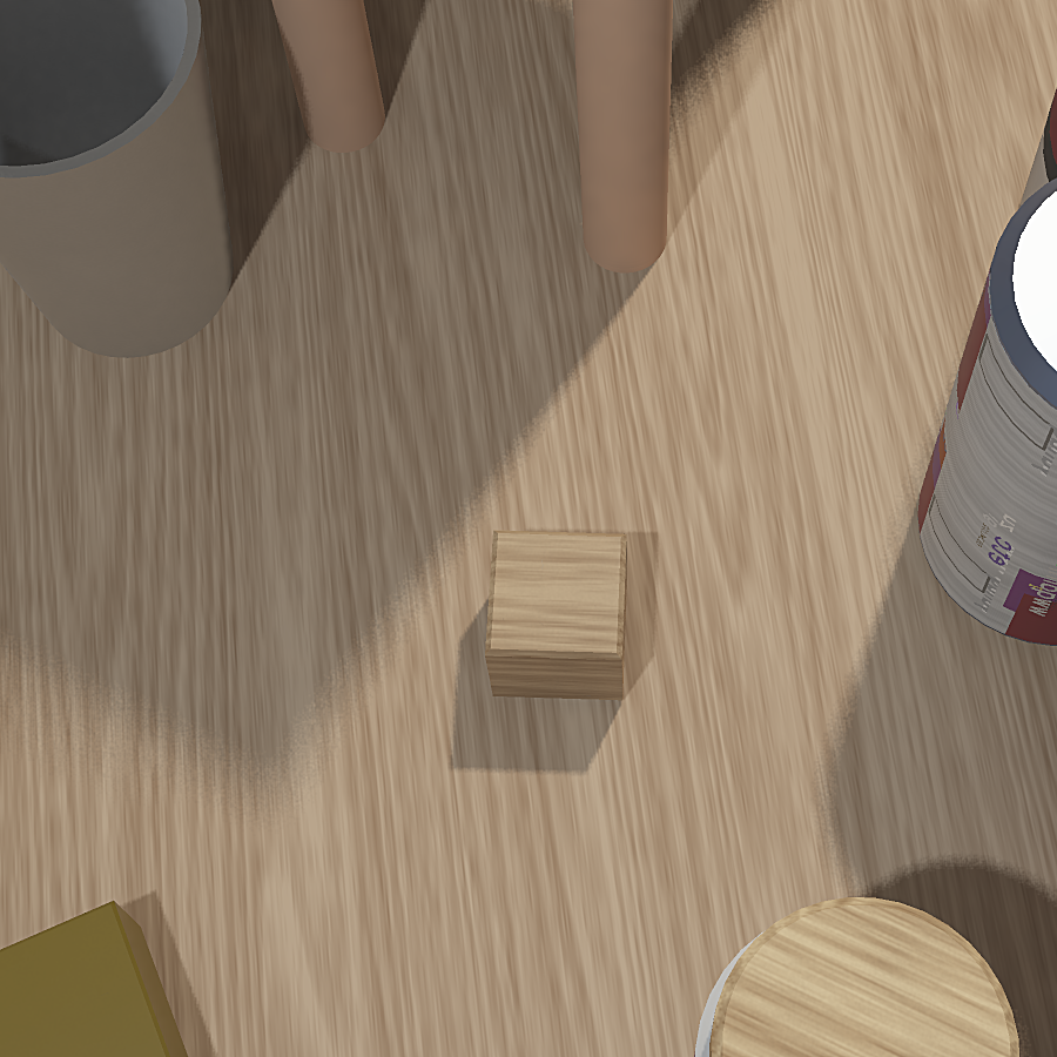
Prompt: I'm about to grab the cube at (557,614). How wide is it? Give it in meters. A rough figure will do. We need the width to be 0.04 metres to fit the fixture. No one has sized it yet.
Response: 0.03

